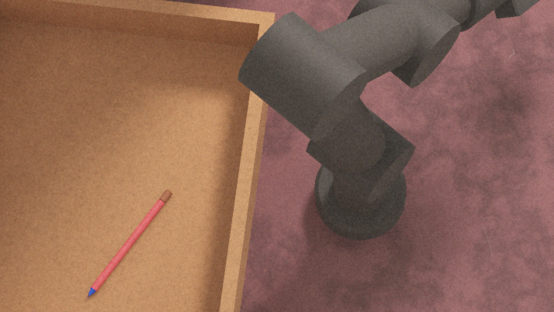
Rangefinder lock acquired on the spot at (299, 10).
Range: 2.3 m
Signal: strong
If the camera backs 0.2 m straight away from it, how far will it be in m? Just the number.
2.5

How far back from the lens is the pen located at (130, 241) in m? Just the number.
2.2

